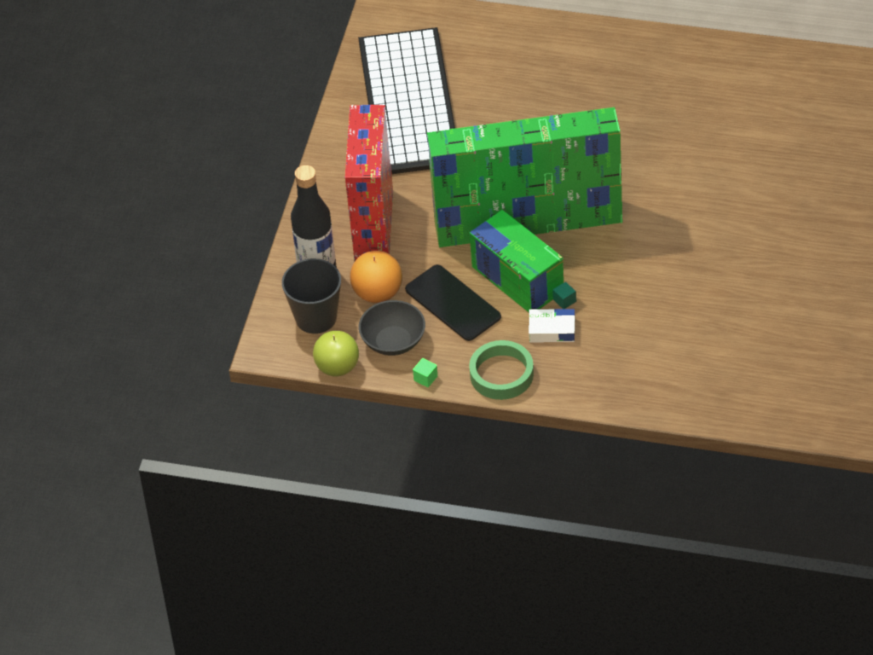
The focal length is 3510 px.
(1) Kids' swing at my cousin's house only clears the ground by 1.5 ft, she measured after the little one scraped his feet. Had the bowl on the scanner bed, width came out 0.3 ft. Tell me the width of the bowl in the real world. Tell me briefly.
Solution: 0.3 ft wide.
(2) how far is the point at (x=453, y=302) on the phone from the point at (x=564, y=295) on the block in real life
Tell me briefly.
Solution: 0.5 ft
